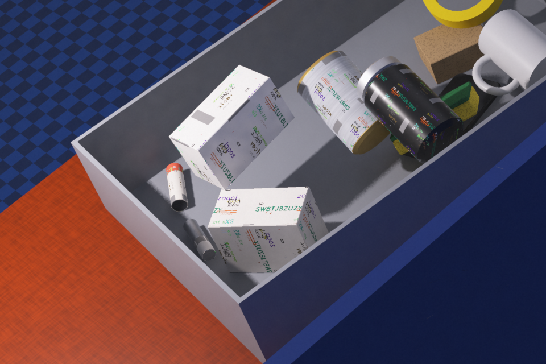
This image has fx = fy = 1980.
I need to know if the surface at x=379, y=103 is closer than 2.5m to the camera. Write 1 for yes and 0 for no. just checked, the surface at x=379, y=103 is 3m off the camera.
0

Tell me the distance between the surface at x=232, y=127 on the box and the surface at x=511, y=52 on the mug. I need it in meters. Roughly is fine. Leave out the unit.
0.5

